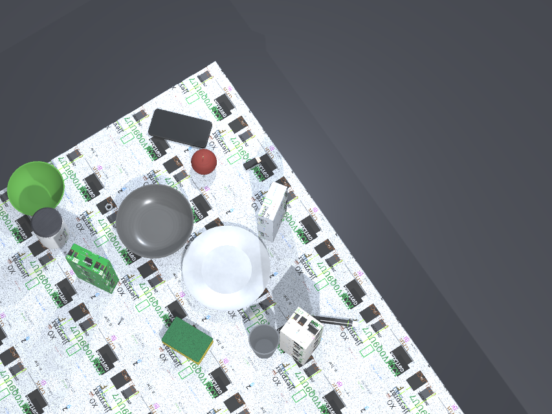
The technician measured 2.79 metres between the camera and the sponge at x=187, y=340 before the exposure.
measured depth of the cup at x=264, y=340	2.82 metres
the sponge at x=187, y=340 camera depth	2.79 metres
